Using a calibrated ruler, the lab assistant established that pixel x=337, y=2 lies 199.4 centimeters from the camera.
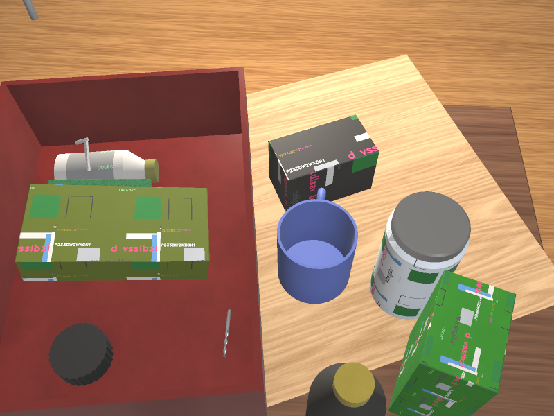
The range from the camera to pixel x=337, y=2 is 199.4 centimeters.
